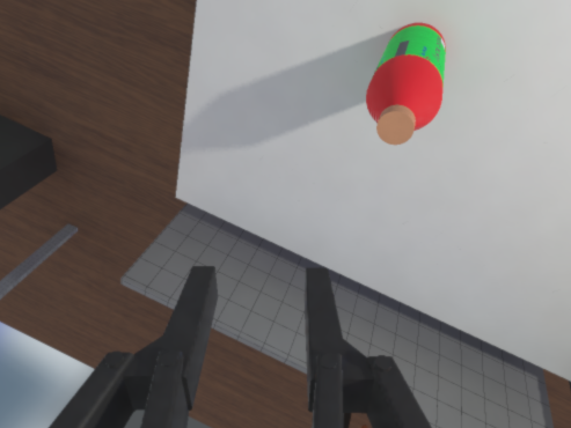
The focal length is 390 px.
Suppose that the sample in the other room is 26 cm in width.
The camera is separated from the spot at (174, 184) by 204.6 cm.
